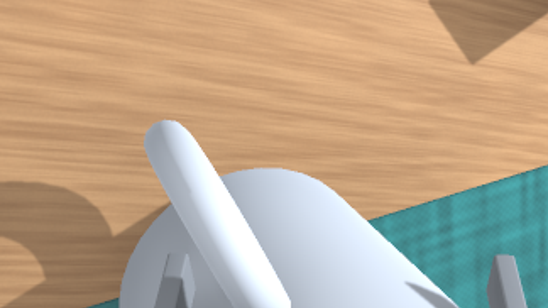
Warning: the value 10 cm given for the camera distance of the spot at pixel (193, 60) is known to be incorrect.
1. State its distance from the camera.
Approx. 18.3 cm.
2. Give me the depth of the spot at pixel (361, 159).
Approx. 21.2 cm.
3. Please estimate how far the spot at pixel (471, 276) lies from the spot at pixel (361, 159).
Approx. 6.9 cm.
